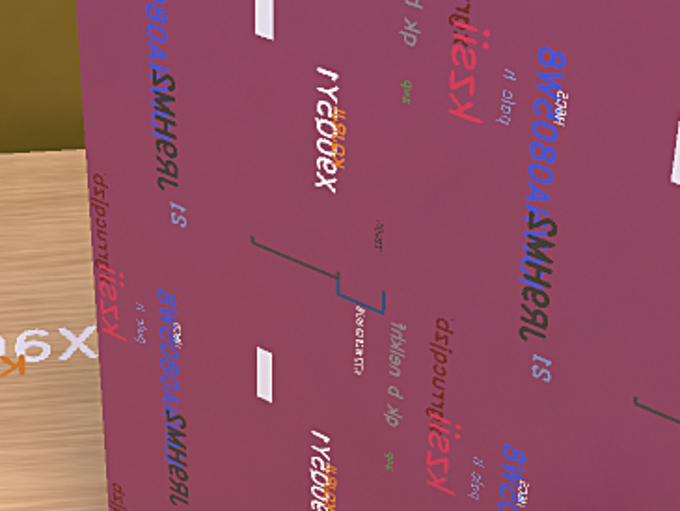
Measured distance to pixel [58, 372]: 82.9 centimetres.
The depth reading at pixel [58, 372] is 82.9 centimetres.
